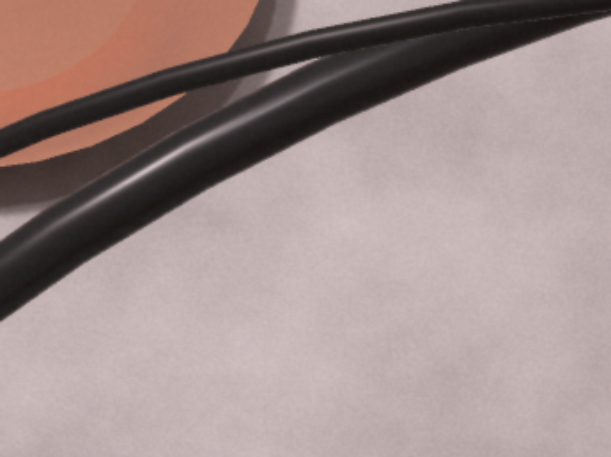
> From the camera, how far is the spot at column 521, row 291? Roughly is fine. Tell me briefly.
I'd estimate 0.59 m.
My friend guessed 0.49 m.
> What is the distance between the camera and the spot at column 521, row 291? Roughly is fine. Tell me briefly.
It's roughly 0.59 m from the lens.
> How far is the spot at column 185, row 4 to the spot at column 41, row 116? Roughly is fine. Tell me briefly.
Just about 0.33 m.
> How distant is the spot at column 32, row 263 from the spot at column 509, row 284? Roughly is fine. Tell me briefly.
Roughly 0.24 m.
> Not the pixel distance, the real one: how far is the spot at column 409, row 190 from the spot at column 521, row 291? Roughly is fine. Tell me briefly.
Roughly 0.04 m.
